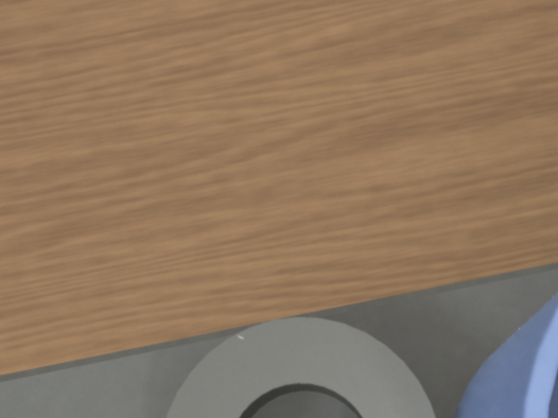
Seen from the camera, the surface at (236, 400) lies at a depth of 8.6 inches.
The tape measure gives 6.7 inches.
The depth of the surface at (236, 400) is 6.7 inches.
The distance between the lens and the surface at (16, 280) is 32.6 inches.
